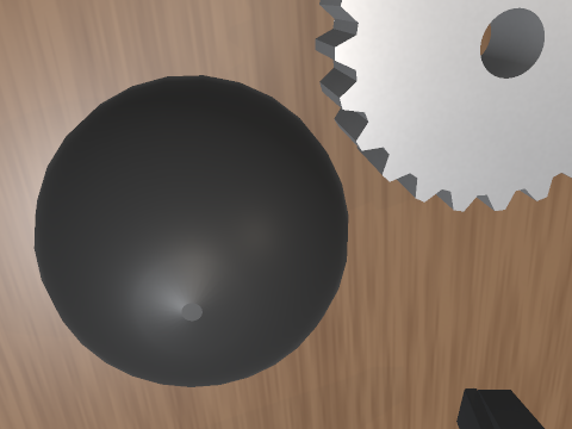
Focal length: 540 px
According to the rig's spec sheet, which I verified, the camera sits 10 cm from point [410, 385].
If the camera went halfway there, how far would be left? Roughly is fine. 5 cm
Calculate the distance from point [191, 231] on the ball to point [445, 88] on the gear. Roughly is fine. Approx. 4 cm
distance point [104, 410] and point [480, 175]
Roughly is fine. Approx. 7 cm
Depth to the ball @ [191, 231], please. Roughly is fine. Approx. 5 cm
